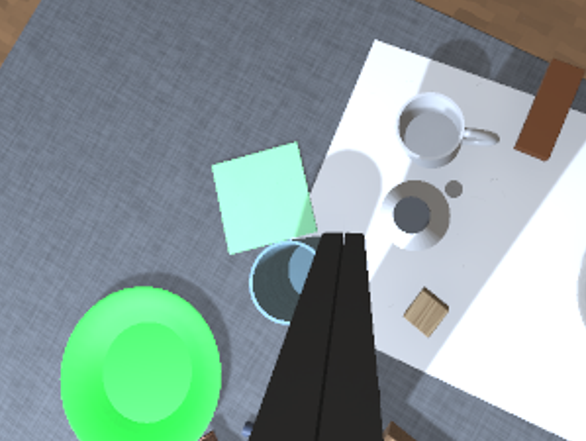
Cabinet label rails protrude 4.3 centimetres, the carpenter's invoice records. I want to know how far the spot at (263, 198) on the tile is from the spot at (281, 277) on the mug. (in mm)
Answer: Around 95 mm, point to point.
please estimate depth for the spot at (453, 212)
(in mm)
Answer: 537 mm or so.
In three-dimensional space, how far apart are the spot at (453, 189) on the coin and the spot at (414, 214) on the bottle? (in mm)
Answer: About 160 mm apart.
